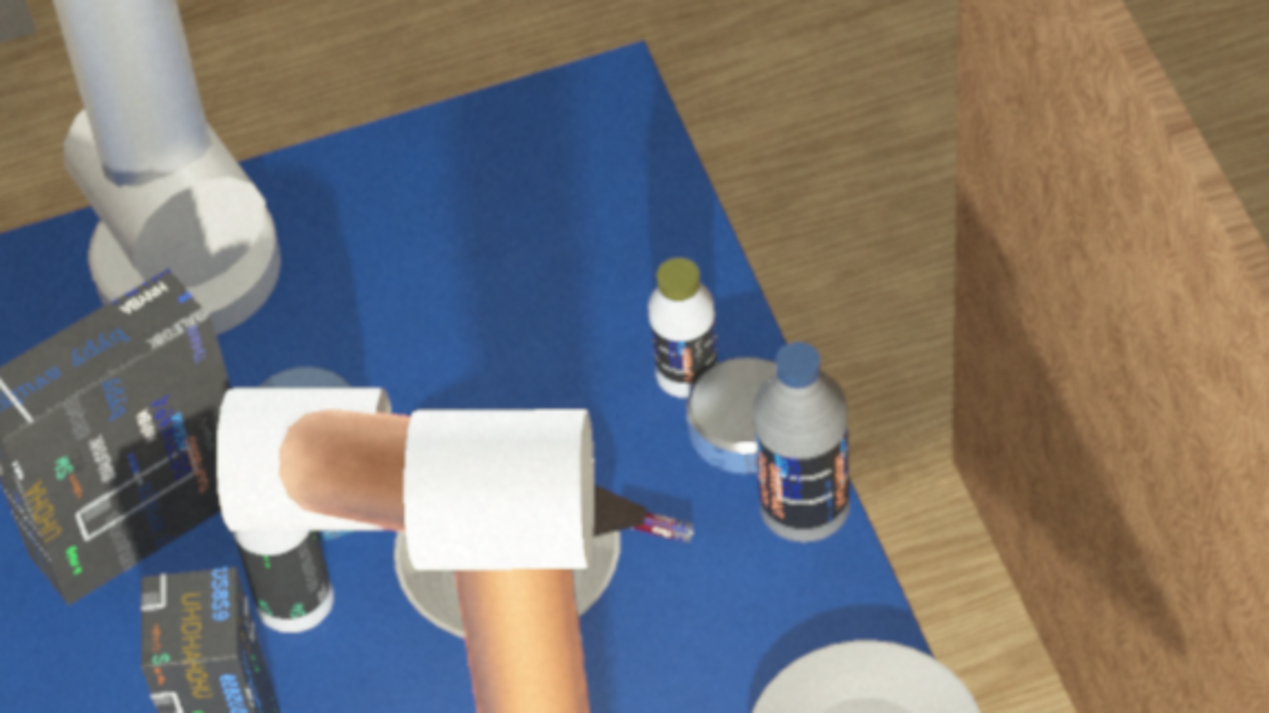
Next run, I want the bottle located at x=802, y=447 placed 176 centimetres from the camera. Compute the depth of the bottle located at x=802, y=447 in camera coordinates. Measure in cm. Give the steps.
Physical size: about 6.2 cm
Endpoints: (755, 443), (845, 439)
Size in the image = sqrt((845 - 755)^2 + (443 - 439)^2) = 90 px
Focal length: about 3340 px
Depth = focal length * physical size / size in the image = 3340 * 6.2 / 90 = 230.1 cm
